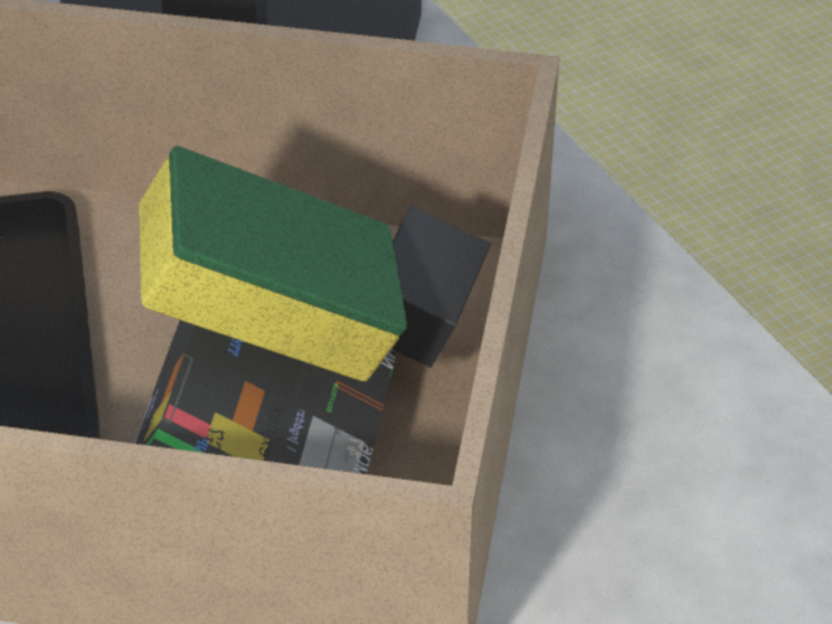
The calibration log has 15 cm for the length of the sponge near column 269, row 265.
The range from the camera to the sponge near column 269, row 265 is 101 cm.
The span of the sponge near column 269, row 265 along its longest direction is 15 cm.
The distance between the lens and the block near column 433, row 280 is 111 cm.
